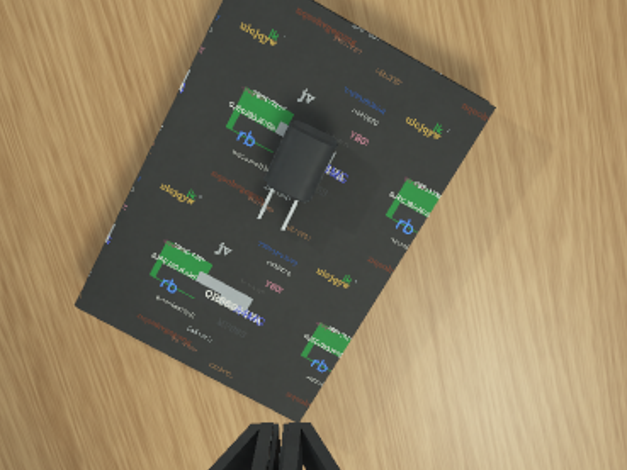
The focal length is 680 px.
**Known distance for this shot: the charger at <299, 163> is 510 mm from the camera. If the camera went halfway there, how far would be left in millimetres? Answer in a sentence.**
It works out to 255 millimeters.

